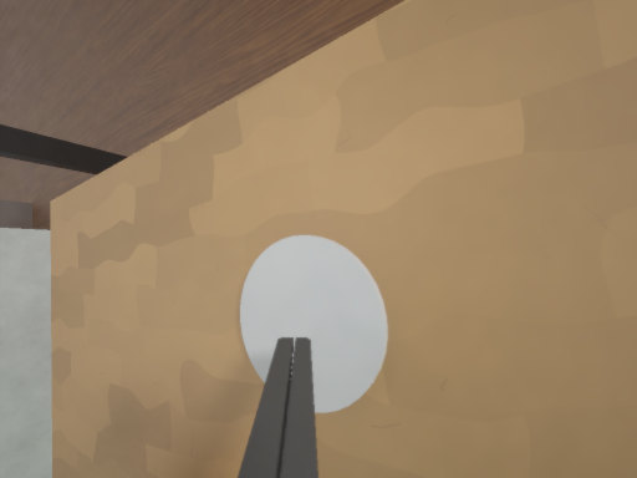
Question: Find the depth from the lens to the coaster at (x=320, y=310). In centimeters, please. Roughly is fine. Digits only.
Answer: 14

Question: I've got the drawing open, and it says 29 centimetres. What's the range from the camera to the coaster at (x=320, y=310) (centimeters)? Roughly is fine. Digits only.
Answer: 29

